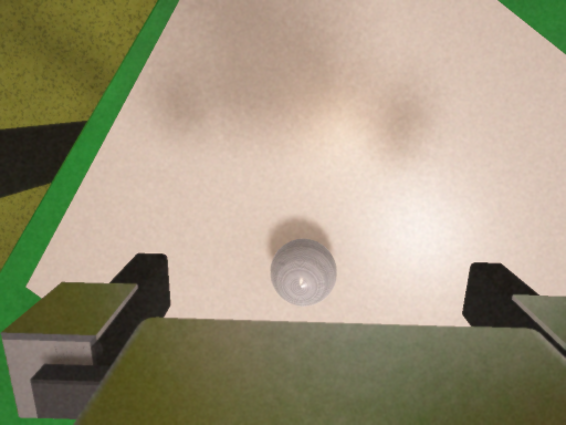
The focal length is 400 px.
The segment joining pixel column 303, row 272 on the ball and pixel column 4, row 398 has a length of 30.1 cm.
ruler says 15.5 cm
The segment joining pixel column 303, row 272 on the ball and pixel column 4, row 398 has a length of 15.5 cm.
